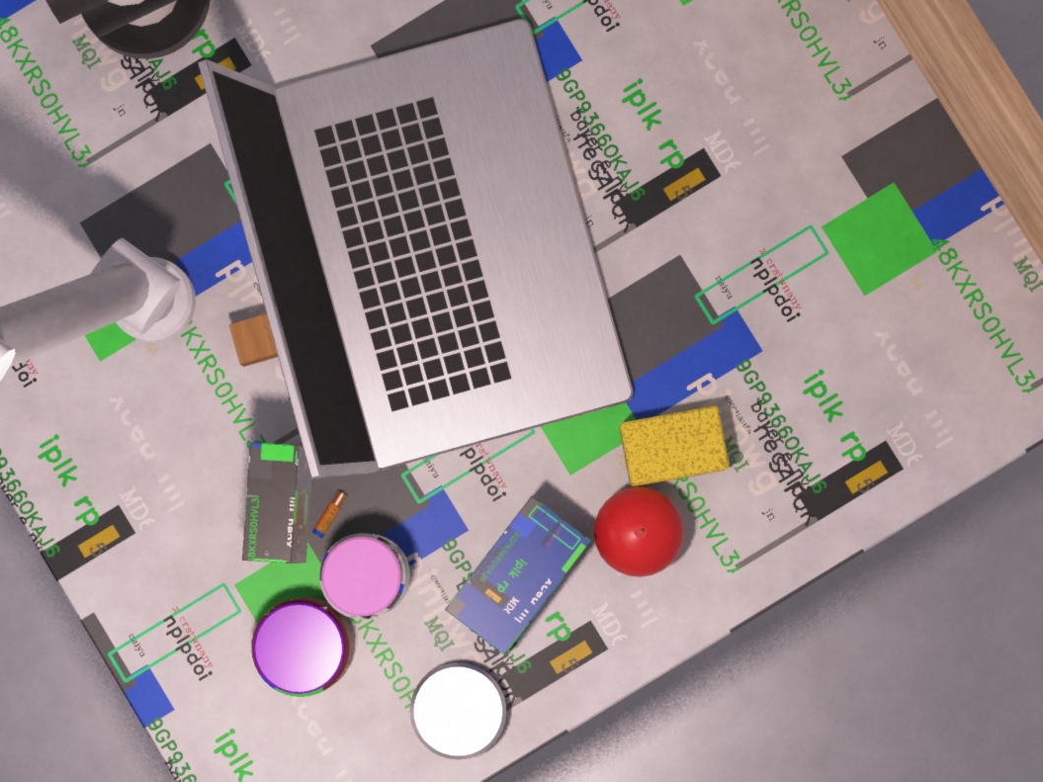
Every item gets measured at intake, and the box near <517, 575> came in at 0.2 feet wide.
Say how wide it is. 0.2 feet
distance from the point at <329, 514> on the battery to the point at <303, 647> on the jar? Approx. 0.5 feet
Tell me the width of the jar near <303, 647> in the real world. Approx. 0.3 feet
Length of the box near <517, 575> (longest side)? Approx. 0.4 feet
